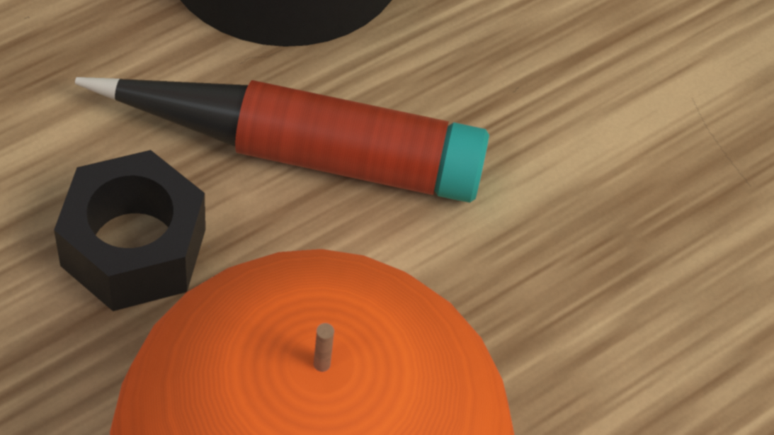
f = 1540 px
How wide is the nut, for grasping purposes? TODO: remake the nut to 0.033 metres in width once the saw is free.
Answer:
Roughly 0.029 metres.
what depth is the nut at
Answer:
Roughly 0.305 metres.
